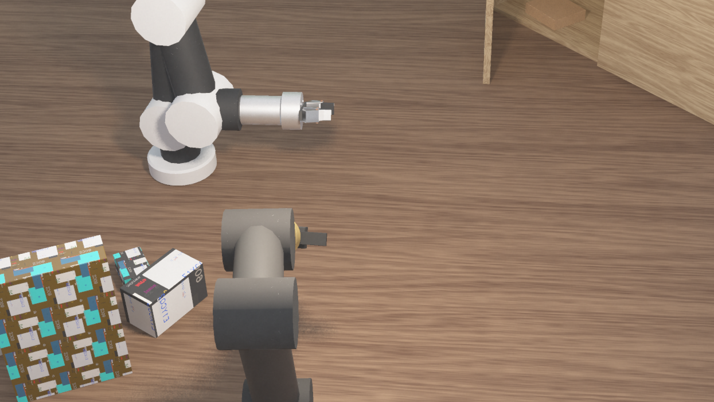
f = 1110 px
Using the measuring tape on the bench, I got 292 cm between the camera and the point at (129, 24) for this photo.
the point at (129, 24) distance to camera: 292 cm
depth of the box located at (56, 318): 180 cm
